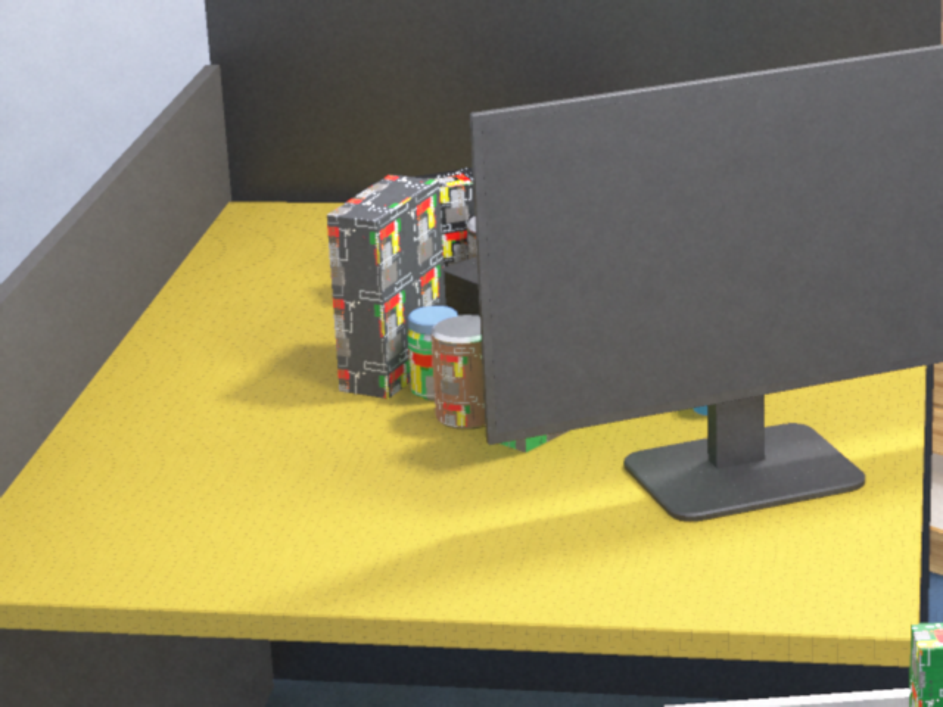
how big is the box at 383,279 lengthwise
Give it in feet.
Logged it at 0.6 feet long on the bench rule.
0.6 feet
